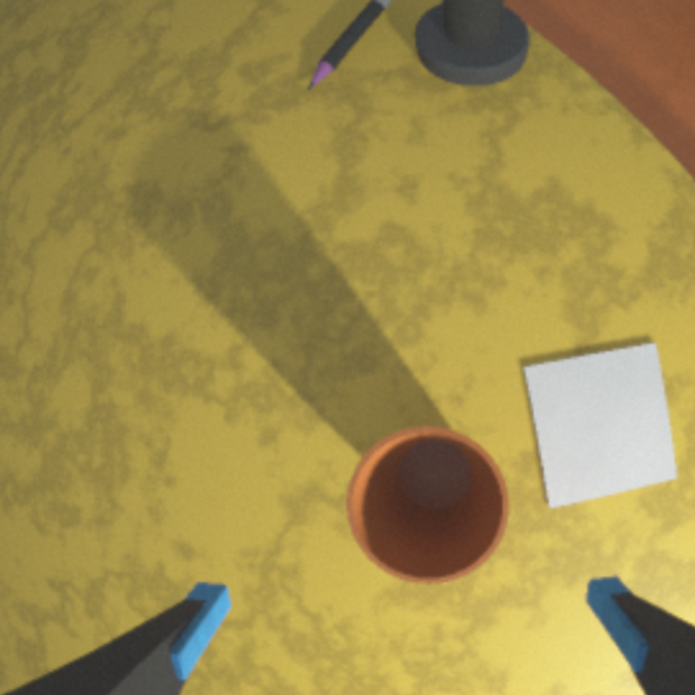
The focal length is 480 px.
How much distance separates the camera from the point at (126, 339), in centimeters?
37.1
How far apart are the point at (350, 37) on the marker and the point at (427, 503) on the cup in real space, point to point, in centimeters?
36.9
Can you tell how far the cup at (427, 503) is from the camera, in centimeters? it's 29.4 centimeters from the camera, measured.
29.4
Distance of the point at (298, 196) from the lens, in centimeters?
34
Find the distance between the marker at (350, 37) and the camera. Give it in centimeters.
33.4
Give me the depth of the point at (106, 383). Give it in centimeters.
36.3
